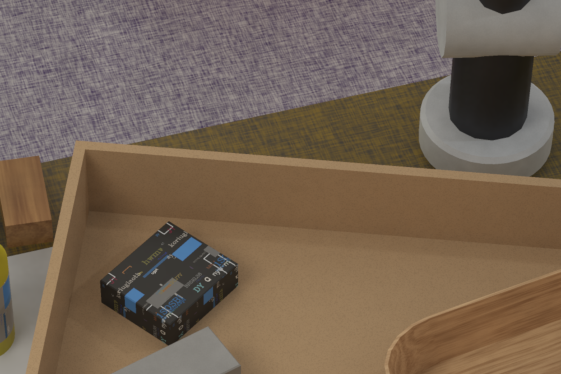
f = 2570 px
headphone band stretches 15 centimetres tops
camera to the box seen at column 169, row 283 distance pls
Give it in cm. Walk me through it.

Real size: about 8.7 cm
Endpoints: (128, 319), (209, 246)
Apparent size = sqrt((209 - 128)^2 + (319 - 246)^2) = 109 px
Distance = focal length * real size / apparent size = 2570 * 8.7 / 109 = 205.1 cm
